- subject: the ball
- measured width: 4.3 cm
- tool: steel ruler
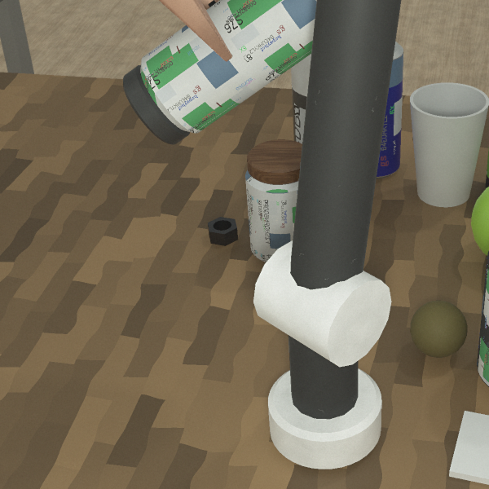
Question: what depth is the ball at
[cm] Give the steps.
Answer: Real size = 4.3 cm (from the question)
Edges: (410, 329), (466, 329)
Apparent size = 466 - 410 = 56 px
Focal length ≈ 970 px
Depth = focal length × real size / apparent size = 970 × 4.3 / 56 = 74.5 cm
